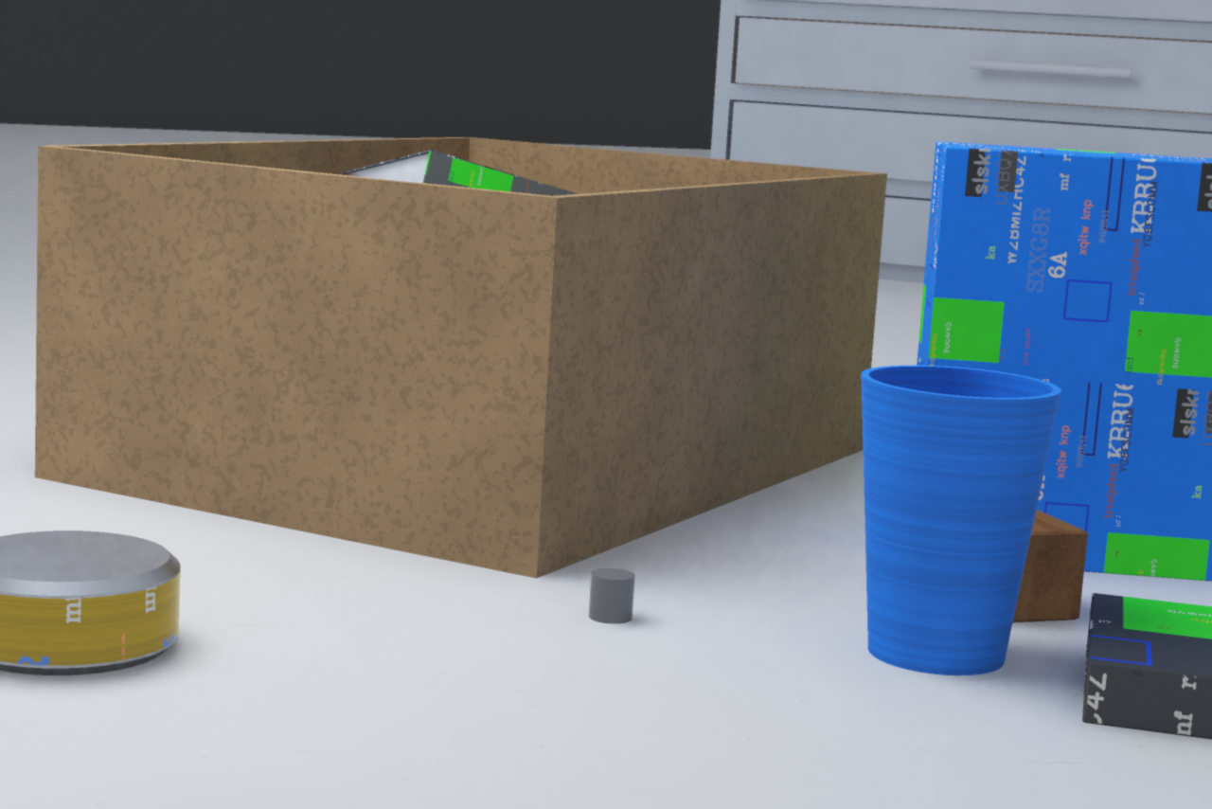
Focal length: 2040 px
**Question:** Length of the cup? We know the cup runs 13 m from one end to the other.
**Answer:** 13 m can't be right. It looks like about 12.9 centimeters.

